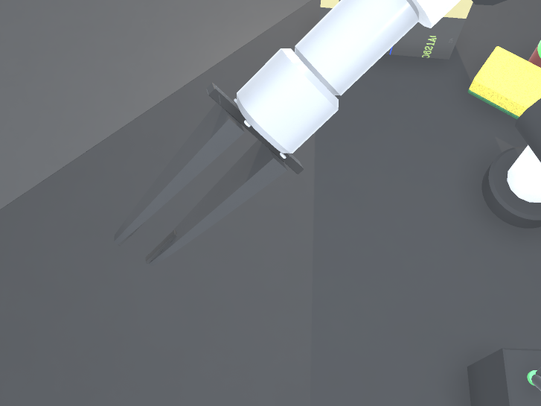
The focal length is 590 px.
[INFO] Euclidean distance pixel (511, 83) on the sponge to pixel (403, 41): 15.6 centimetres
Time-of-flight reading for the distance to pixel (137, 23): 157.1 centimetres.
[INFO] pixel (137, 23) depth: 157.1 centimetres
